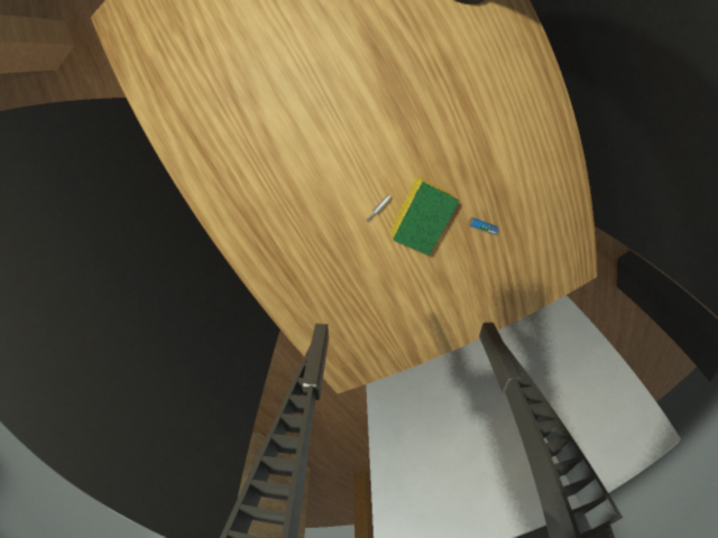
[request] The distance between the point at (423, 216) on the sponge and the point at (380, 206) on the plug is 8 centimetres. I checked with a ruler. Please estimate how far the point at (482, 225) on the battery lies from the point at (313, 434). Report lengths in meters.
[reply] 2.724
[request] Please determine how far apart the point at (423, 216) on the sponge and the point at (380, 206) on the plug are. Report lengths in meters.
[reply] 0.08
